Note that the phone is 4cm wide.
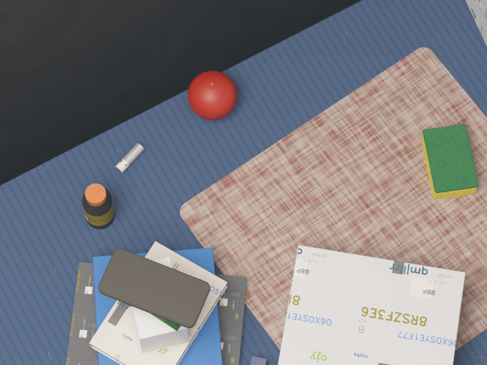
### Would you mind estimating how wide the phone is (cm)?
4cm

